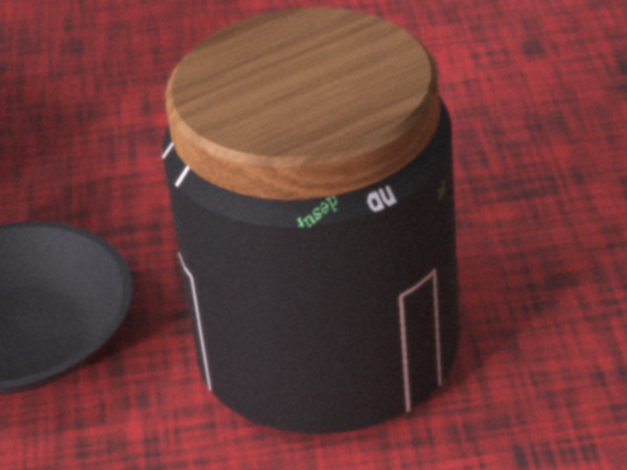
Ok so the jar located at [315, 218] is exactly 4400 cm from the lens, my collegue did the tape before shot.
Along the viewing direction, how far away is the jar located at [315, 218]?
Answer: About 48.6 cm, going by the photo. Is 4400 cm a typo?
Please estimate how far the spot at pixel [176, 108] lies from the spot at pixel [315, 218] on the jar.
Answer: 5.2 cm
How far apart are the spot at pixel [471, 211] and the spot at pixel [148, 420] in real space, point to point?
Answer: 14.3 cm
